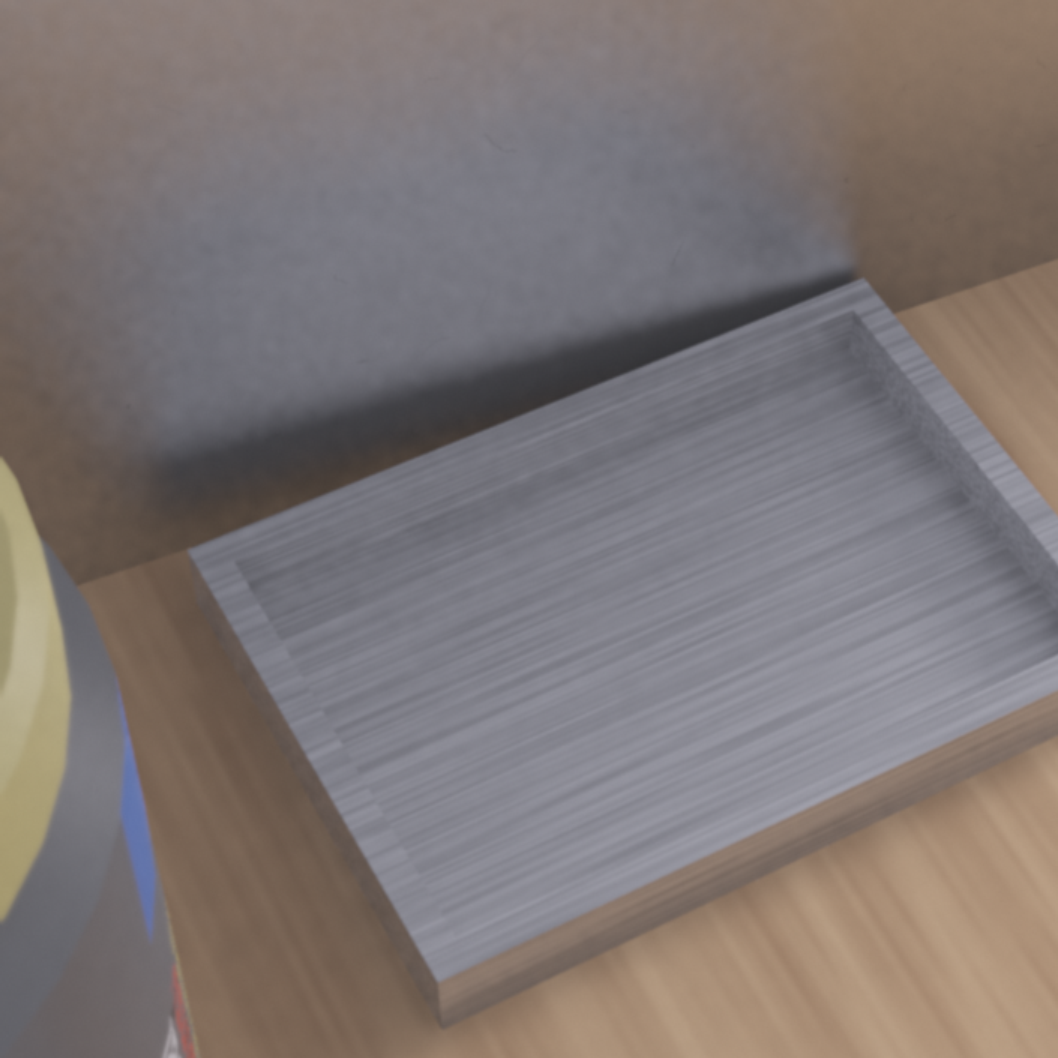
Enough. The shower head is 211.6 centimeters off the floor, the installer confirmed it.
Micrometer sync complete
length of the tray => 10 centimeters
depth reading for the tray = 36.6 centimeters
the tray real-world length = 10 centimeters
